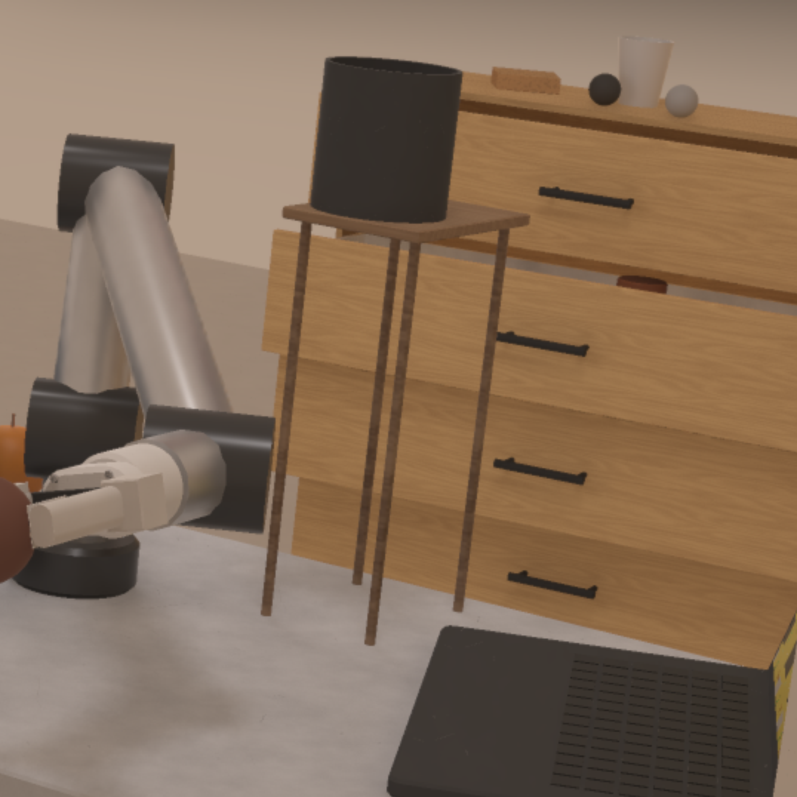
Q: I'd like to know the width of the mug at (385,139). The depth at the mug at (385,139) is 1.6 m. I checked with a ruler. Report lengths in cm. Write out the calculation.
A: Depth = 160.0 cm (as stated)
Edges: (317, 132), (454, 147)
Size in the image = √((454 − 317)² + (147 − 132)²) = 138 px
Focal length ≈ 2840 px
True size = depth × size in the image ÷ focal length = 160.0 × 138 ÷ 2840 = 7.8 cm
